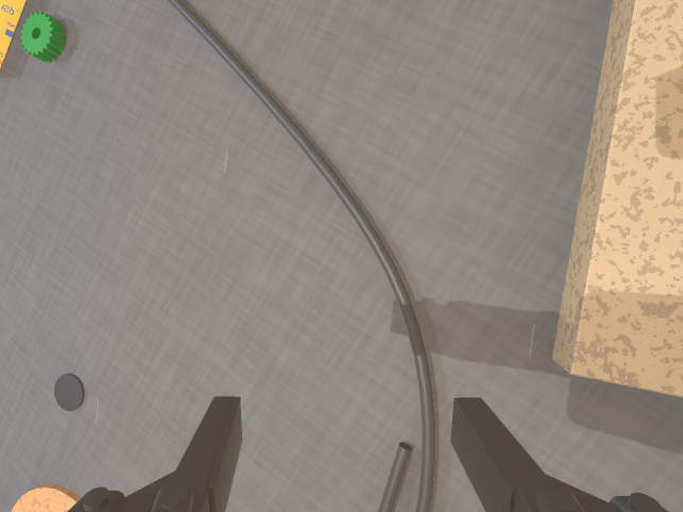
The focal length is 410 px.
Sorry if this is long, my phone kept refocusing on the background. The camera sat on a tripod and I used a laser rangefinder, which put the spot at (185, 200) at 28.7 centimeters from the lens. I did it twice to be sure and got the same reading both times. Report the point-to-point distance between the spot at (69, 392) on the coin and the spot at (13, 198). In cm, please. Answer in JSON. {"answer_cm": 17.4}
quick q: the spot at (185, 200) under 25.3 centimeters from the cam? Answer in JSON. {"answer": false}
